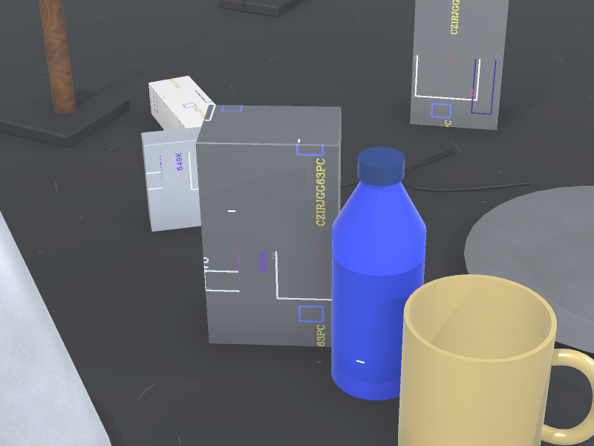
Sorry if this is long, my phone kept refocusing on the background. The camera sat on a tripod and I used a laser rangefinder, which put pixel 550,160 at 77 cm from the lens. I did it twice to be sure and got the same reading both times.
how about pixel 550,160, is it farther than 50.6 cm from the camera yes
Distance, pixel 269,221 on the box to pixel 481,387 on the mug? 14.9 cm
